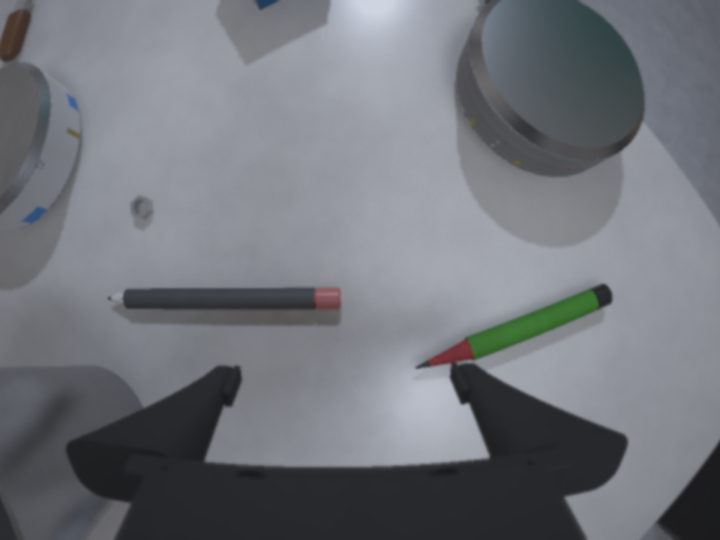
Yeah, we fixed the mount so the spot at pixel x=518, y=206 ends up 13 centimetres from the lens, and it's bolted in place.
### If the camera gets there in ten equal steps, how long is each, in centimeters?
1.3

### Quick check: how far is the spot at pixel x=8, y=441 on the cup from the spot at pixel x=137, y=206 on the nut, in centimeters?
8.9

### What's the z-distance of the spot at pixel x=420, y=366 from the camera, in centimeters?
12.3

